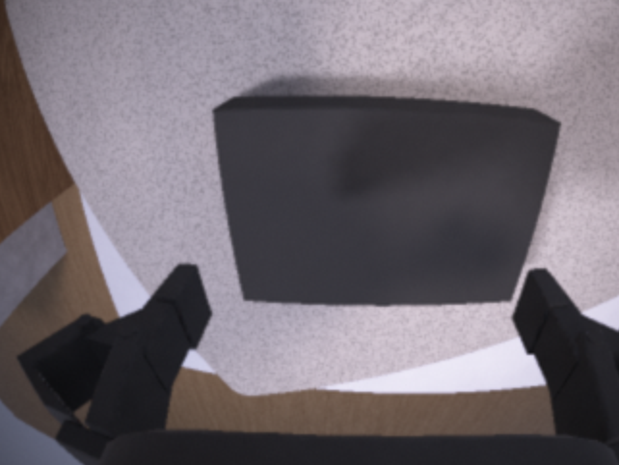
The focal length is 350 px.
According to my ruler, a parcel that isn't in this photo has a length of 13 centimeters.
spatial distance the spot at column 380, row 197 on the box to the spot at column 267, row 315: 12.1 centimeters
